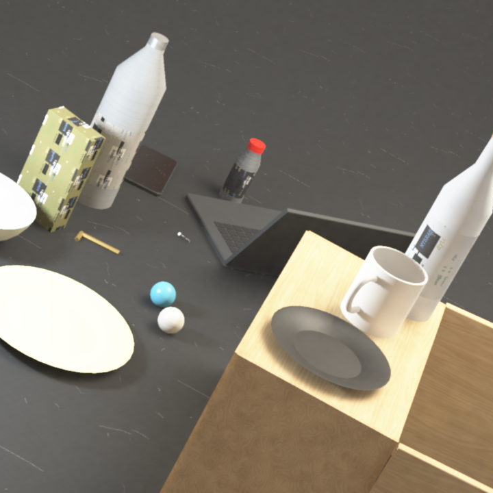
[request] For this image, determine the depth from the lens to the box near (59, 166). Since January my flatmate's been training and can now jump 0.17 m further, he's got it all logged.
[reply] 2.75 m
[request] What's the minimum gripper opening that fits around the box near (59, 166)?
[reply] 0.1 m
